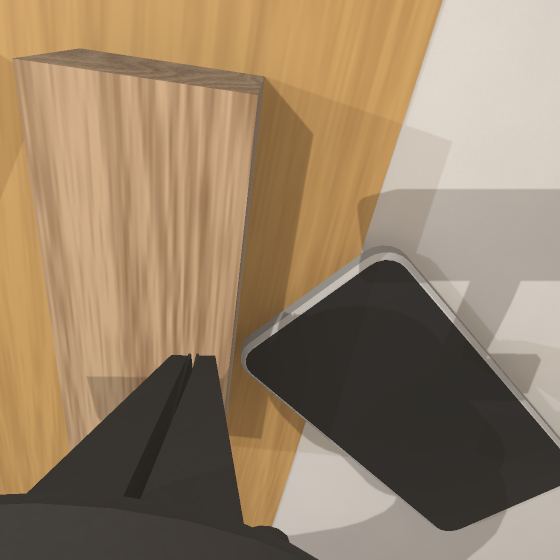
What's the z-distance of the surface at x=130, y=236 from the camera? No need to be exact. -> Approx. 11 centimeters.
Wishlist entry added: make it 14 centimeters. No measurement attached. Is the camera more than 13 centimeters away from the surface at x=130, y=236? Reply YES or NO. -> NO.
